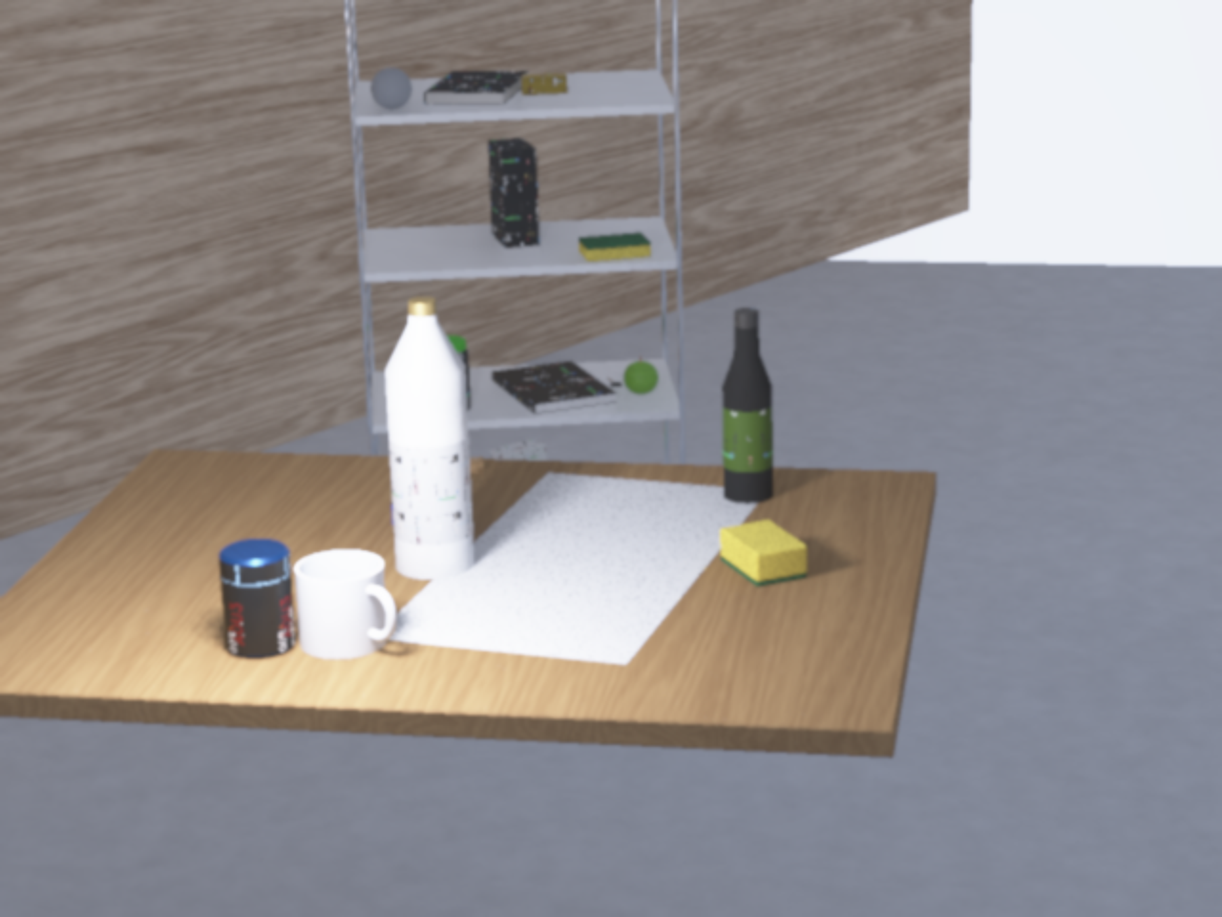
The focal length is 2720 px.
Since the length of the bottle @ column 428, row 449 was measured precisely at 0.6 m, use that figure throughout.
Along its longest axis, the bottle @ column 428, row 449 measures 0.6 m.
